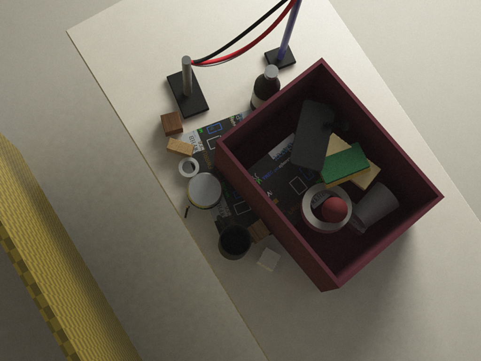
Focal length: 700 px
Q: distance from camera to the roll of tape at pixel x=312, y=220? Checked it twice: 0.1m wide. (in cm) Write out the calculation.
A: True size = 10.0 cm (as stated)
Edges: (303, 196), (349, 219)
Size in the image = sqrt((349 - 303)^2 + (219 - 196)^2) = 51 px
Depth = focal length * true size / size in the image = 700 * 10.0 / 51 = 137.3 cm
